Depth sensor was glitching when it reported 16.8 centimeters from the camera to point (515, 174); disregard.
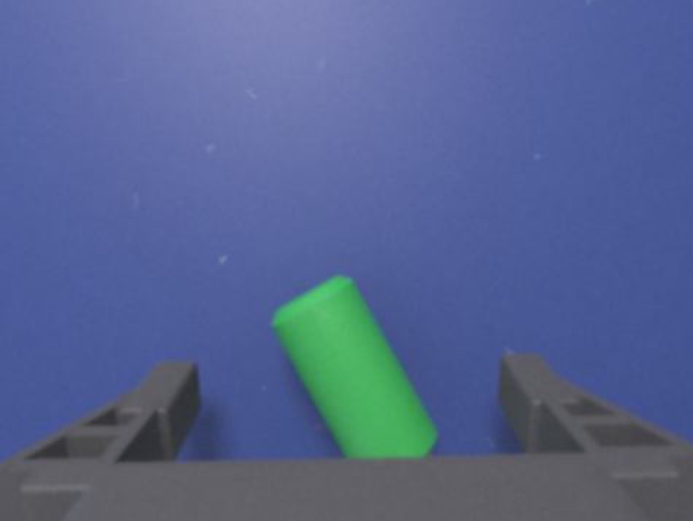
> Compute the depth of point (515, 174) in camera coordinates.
14.4 centimeters
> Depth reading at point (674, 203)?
14.6 centimeters
